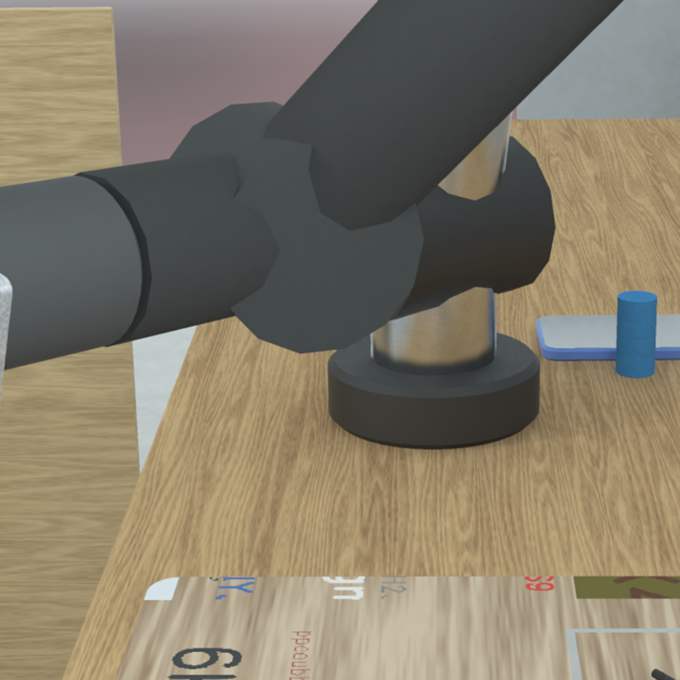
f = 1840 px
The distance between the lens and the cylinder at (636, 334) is 43 in.
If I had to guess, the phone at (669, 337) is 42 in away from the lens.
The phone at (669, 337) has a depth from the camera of 45 in.
